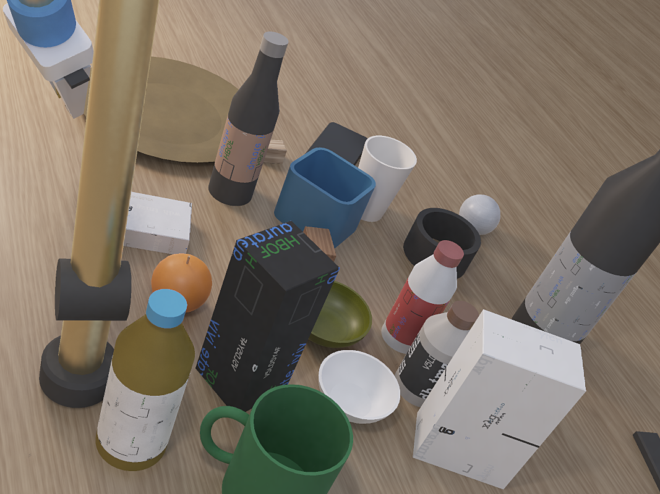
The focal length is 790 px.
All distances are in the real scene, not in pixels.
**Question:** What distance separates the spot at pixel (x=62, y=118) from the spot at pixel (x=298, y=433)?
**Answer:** I'd say 0.576 meters.

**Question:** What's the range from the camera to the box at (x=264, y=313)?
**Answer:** It's roughly 0.702 meters from the lens.

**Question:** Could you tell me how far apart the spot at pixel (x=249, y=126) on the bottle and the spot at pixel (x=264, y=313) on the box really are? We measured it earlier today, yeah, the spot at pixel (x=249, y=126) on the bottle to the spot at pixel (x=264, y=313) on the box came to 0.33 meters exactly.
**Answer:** The stated value is 0.33 meters.

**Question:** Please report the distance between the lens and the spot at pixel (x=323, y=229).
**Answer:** Depth: 1.006 meters.

